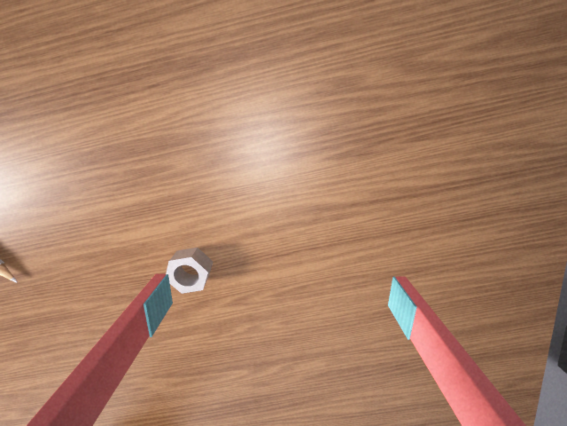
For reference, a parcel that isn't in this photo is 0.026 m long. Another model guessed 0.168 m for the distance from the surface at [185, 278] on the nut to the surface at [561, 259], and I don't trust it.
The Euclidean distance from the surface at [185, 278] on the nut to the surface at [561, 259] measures 0.33 m.
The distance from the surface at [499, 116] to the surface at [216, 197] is 0.217 m.
